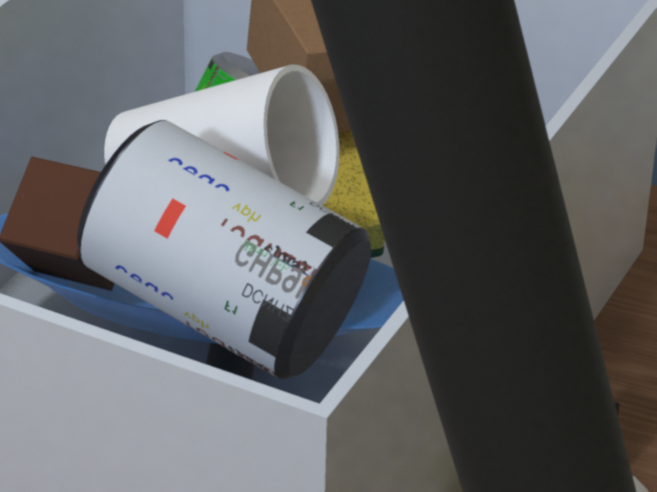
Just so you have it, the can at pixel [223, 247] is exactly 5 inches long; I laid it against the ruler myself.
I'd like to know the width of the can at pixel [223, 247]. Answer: approx. 2.9 inches
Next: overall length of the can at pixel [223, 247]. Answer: 5 inches
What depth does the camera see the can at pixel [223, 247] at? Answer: approx. 36 inches
